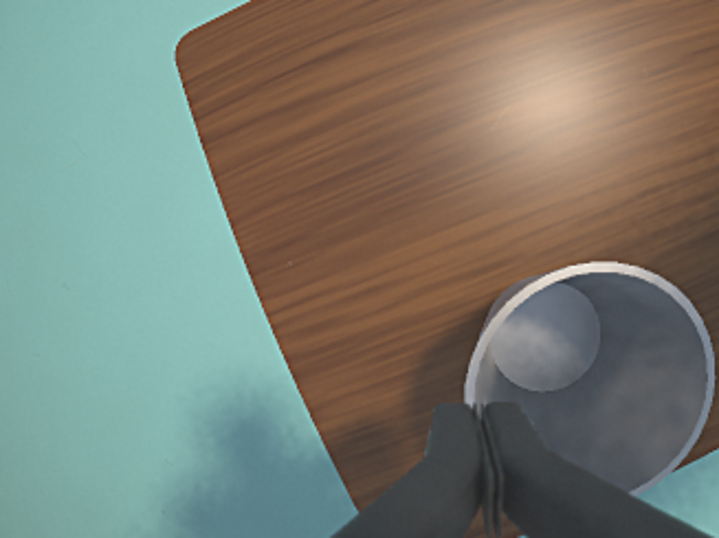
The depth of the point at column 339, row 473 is 11 in.
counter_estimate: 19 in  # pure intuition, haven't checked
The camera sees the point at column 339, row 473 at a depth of 11 in.
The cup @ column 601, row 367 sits 10 in from the camera.
